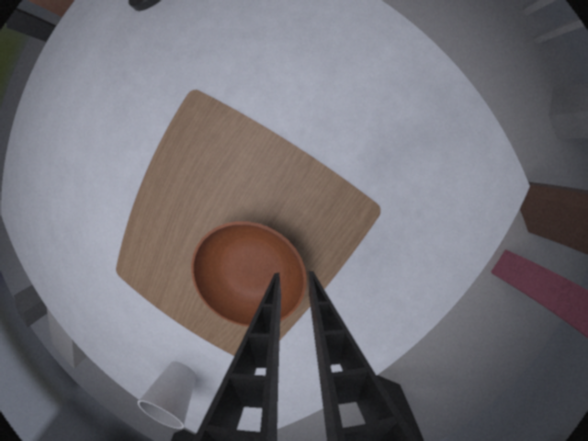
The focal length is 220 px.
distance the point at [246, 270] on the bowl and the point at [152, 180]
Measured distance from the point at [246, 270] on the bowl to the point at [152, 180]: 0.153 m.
0.153 m

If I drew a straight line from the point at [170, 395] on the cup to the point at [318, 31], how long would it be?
about 0.509 m

